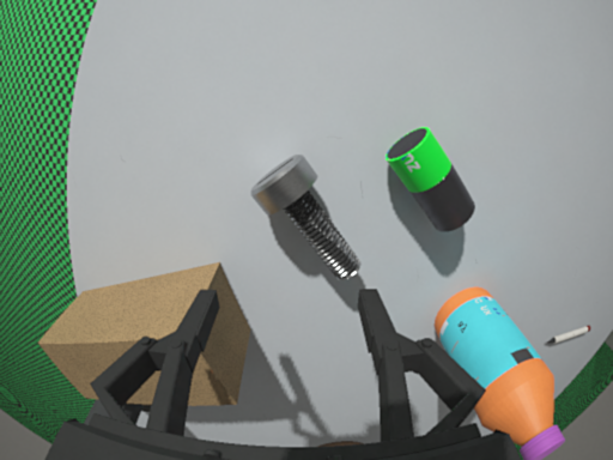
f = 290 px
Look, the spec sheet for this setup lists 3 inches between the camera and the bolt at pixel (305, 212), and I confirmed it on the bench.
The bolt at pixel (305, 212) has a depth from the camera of 3 inches.
